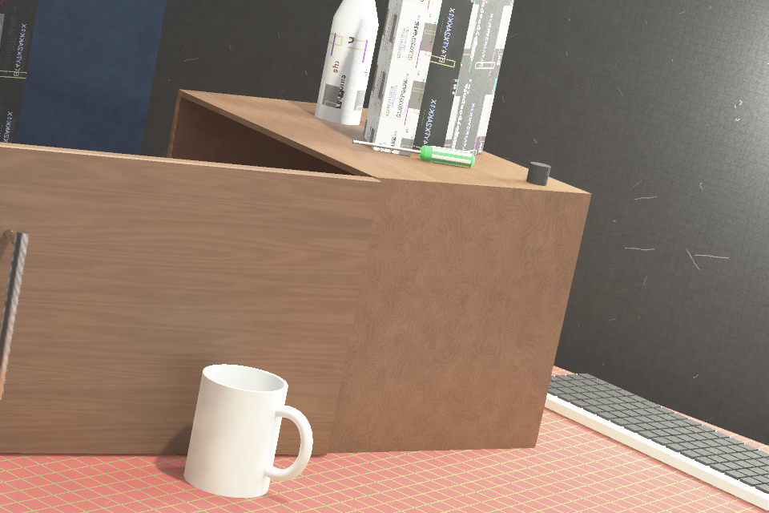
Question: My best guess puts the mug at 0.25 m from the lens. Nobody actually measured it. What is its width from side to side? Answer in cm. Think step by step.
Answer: Depth: about 161.3 cm
Opposite edges: (193, 423), (312, 445)
Span in the image = sqrt((312 - 193)^2 + (445 - 423)^2) = 121 px
Focal length: about 1950 px
Actual span = depth * span in the image / focal length = 161.3 * 121 / 1950 = 10.0 cm
